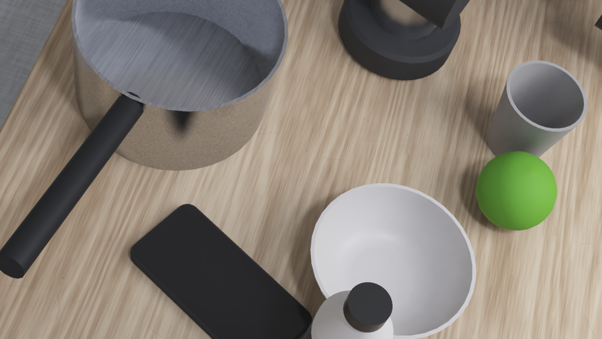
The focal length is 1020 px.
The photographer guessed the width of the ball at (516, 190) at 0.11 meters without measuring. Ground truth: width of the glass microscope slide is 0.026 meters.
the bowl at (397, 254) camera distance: 0.84 meters.
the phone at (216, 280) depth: 0.8 meters.
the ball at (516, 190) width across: 0.06 meters.
